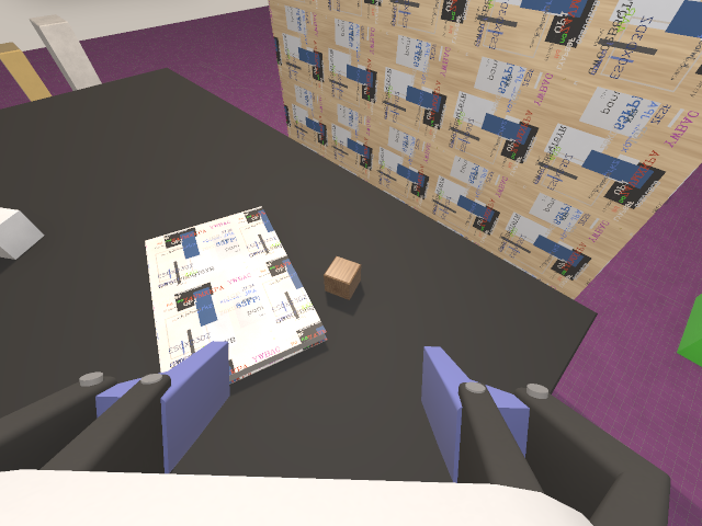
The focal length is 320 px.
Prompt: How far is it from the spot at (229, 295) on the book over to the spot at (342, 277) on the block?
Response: 11.9 cm

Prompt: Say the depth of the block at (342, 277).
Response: 32.9 cm

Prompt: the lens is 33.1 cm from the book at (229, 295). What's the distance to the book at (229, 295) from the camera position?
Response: 33.1 cm

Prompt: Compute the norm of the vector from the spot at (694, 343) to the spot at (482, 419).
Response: 137.7 cm

